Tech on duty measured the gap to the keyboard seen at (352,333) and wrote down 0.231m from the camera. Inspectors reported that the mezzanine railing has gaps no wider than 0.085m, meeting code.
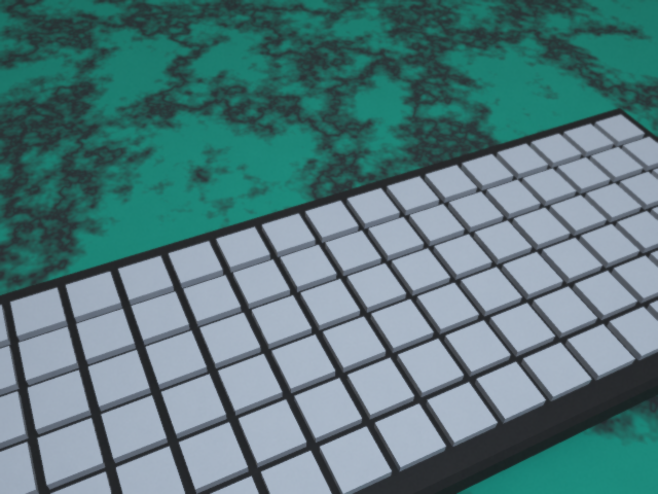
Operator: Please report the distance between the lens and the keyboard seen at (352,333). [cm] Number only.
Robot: 23.1
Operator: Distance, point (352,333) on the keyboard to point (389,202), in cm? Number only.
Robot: 6.9
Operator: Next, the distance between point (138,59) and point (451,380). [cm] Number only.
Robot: 26.2
